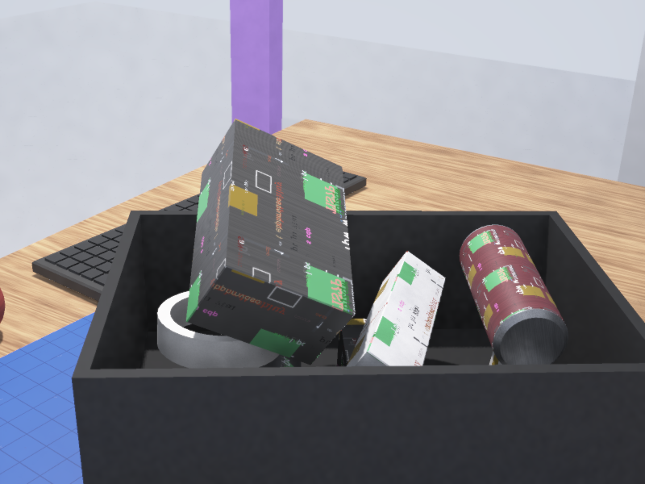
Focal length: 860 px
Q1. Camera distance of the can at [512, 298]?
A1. 609 mm

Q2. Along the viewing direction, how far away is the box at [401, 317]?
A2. 639 mm

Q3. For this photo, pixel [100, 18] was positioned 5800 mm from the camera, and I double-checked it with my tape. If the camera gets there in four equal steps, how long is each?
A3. 1450 mm

